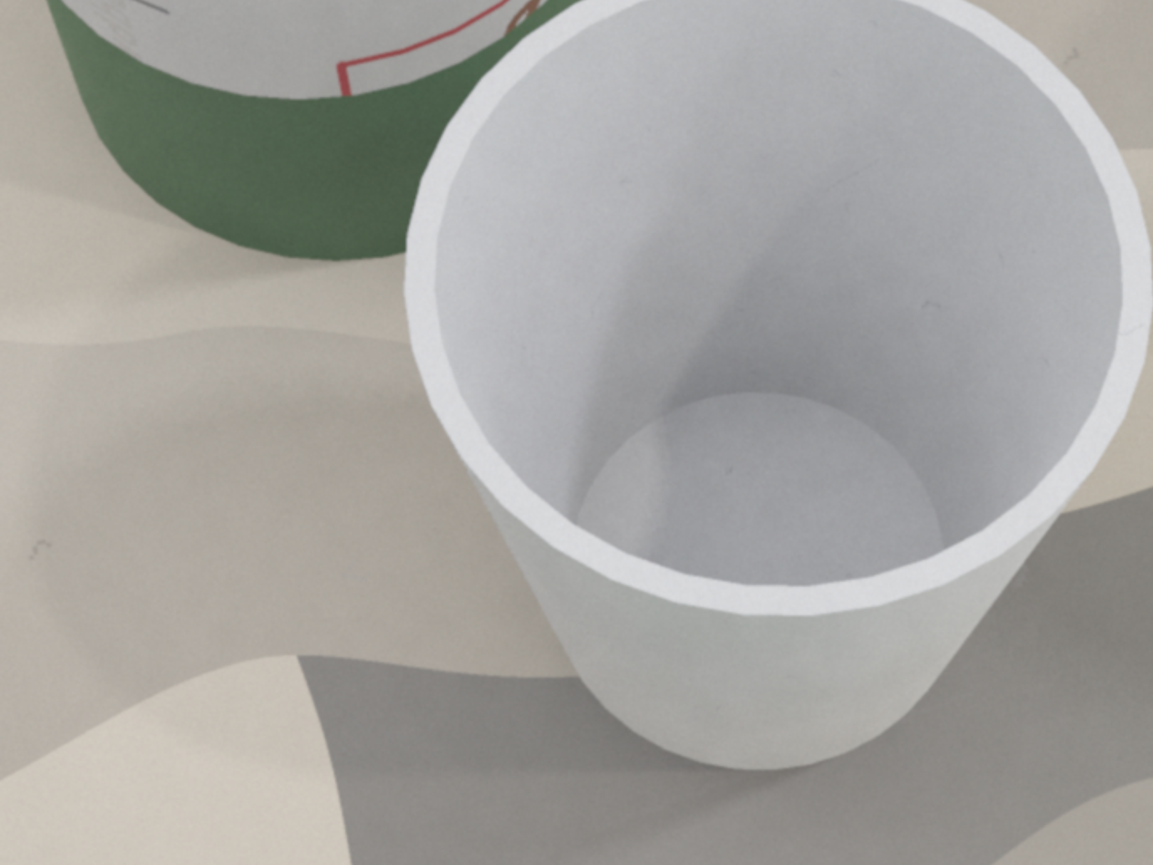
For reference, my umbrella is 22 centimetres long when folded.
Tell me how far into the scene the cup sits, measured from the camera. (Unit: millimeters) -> about 357 mm
